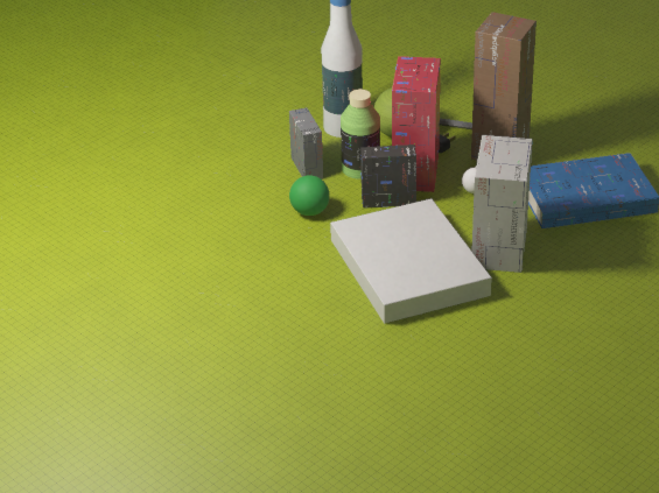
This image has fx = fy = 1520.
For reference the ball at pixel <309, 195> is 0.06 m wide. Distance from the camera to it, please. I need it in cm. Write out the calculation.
Actual size = 6.0 cm (from the question)
Edges: (289, 195), (329, 195)
Size in the image = 329 − 289 = 40 px
Distance from the camera = focal length × actual size / size in the image = 1520 × 6.0 / 40 = 228.0 cm
